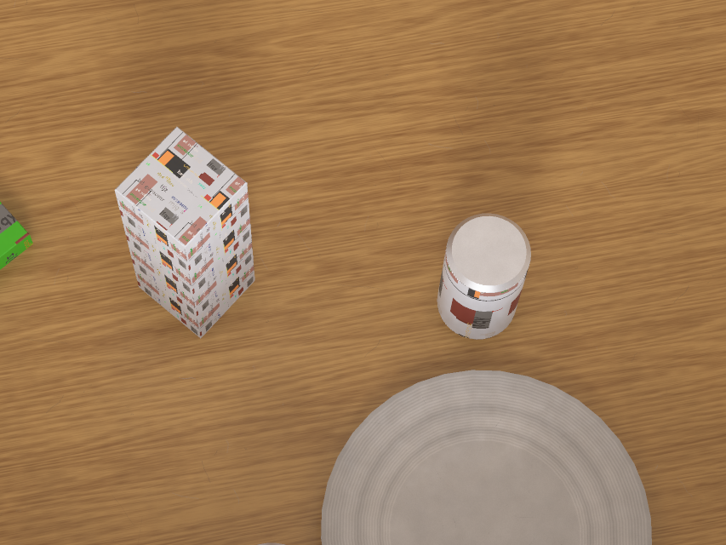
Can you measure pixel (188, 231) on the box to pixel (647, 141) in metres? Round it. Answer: Roughly 0.5m
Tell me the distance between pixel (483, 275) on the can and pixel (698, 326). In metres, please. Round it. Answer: Roughly 0.2m
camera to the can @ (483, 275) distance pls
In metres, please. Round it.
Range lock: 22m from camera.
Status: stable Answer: I think there's been a mix-up: it looks like 1.5m, not 22m.
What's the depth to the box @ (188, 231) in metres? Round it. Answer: Roughly 1.4m
